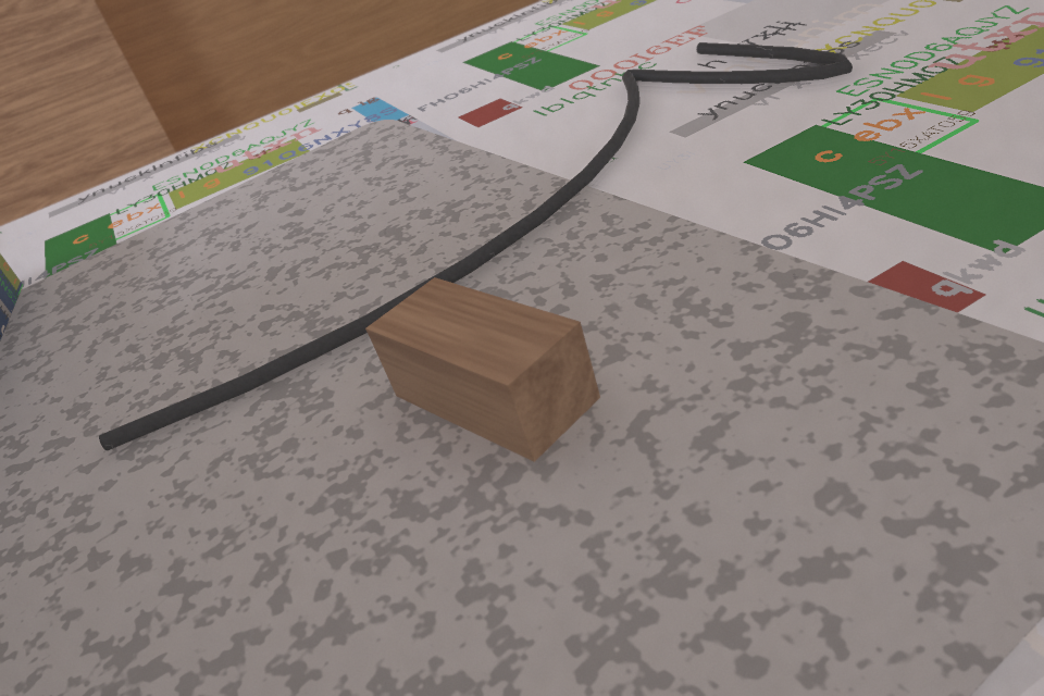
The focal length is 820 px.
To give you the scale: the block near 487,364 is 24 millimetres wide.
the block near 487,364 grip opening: 24 millimetres.
